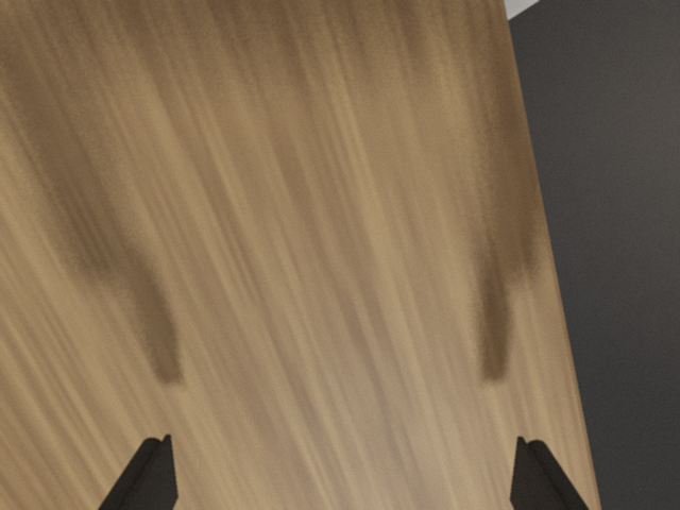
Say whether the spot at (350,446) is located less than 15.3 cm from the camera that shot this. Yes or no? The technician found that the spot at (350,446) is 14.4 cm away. yes
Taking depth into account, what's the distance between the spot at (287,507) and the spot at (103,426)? 6.8 cm
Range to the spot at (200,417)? 14.1 cm
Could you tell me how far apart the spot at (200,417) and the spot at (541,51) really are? 86.2 cm
